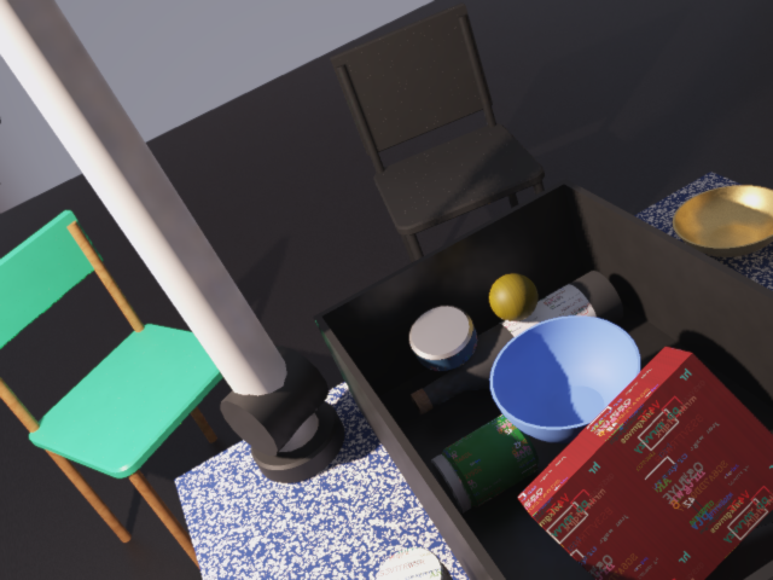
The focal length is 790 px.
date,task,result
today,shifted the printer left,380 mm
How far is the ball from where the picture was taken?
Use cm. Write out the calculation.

Actual span ≈ 6.1 cm
Edge pixels: (489, 297), (538, 297)
Span in the image = 538 - 489 = 49 px
Depth = focal length × actual span / span in the image = 790 × 6.1 / 49 = 98.3 cm
